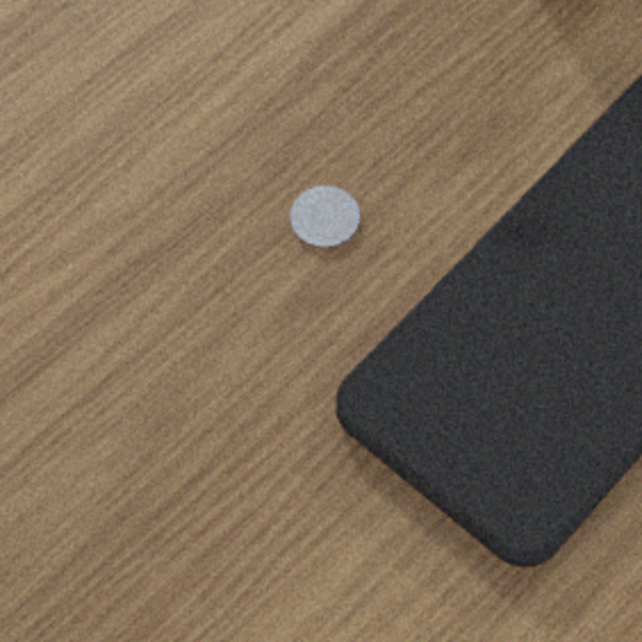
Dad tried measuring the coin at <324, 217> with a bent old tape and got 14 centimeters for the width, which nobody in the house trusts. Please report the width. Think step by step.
Depth ≈ 51.2 cm
Edge pixels: (290, 217), (358, 217)
Apparent size = 358 - 290 = 68 px
Focal length ≈ 1710 px
Physical size = depth · apparent size / focal length = 51.2 · 68 / 1710 = 2.0 cm
